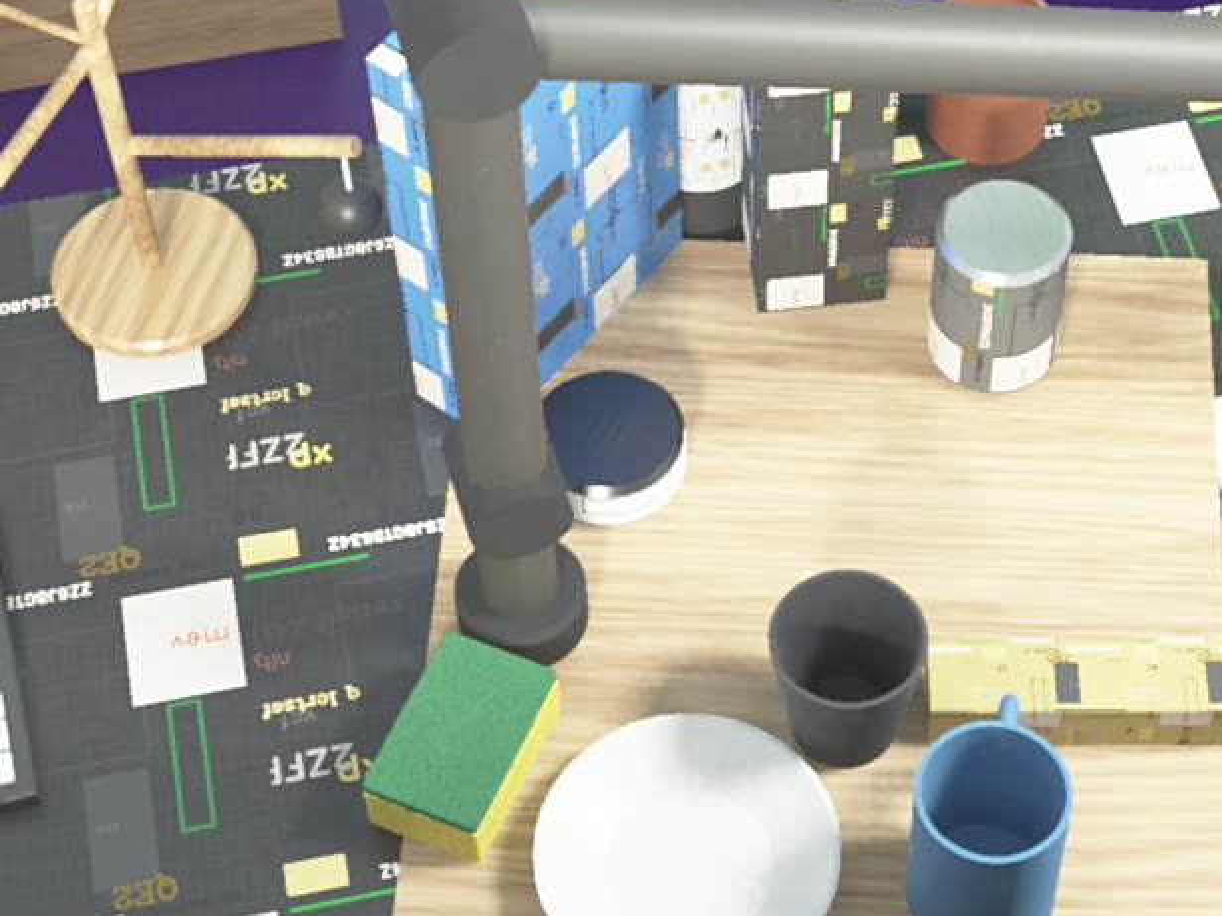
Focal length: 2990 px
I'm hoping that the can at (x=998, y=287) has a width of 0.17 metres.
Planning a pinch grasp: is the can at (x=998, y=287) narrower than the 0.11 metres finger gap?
Yes

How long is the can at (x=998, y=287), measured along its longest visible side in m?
About 0.12 metres

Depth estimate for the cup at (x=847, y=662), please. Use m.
About 1.57 metres

